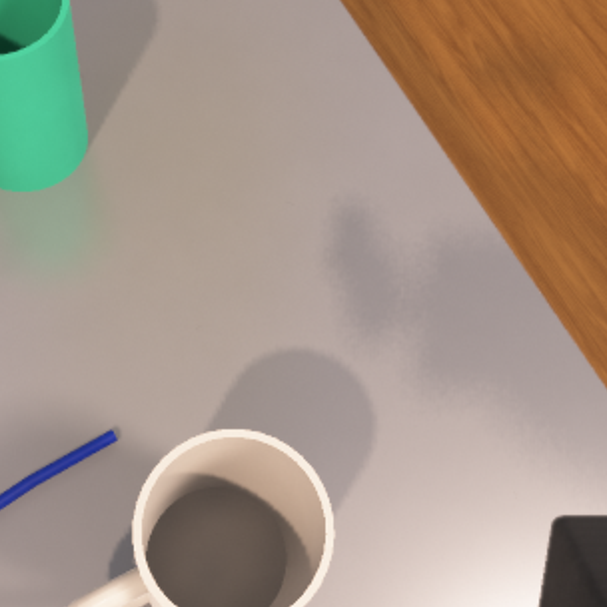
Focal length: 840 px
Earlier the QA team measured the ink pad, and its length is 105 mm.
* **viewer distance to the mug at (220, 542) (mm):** 396
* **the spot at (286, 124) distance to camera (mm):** 496
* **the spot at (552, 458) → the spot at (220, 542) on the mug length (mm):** 177
